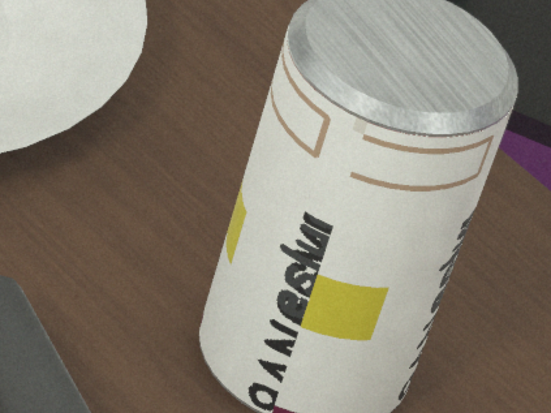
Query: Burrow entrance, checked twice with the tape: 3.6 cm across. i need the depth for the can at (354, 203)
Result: 71.8 cm
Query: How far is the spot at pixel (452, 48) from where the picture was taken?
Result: 72.8 cm
